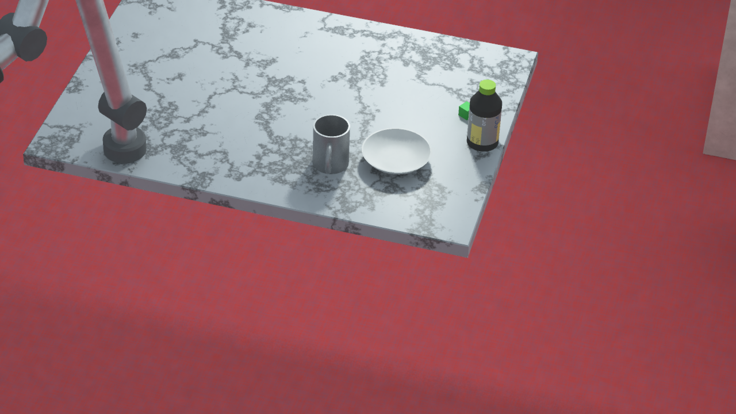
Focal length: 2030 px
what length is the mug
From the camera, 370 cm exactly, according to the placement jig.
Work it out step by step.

Distance = 370.0 cm (from the question)
Endpoints: (331, 114), (331, 173)
Size in the image = 173 - 114 = 59 px
Real size = distance × size in the image / focal length = 370.0 × 59 / 2030 = 10.8 cm
